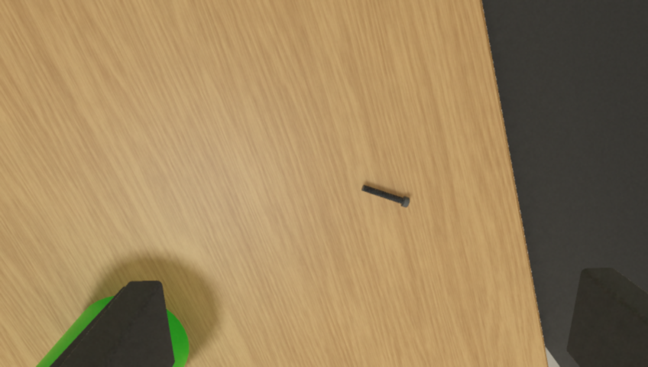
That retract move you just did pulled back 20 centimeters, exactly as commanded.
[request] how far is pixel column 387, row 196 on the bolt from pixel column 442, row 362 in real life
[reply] Estimated: 16.1 centimeters.
